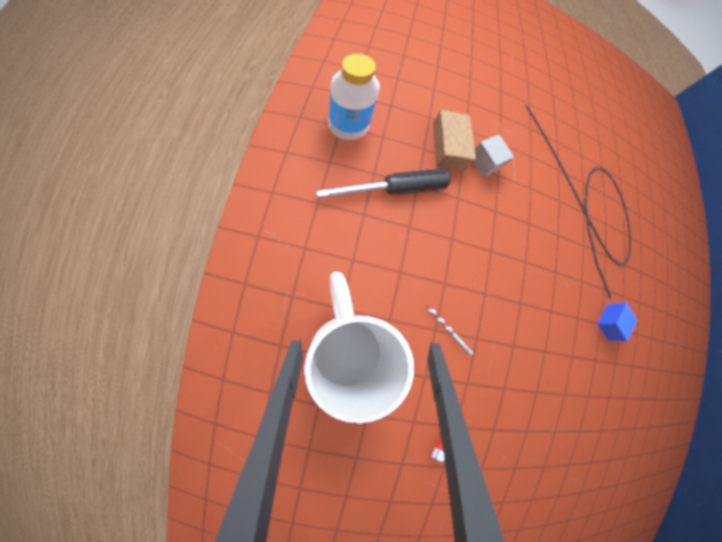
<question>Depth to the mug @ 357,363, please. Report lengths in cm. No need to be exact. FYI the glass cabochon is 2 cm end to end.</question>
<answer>30 cm</answer>
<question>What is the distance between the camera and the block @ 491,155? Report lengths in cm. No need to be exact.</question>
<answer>32 cm</answer>
